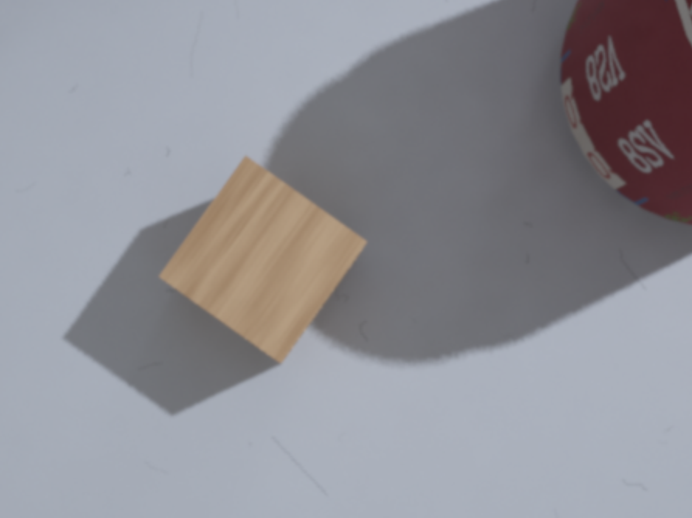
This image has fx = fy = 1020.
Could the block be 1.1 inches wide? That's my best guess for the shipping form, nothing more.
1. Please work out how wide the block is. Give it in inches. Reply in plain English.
That'd be about 1.5 inches.
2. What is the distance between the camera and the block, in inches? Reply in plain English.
Estimated at 10.3 inches.
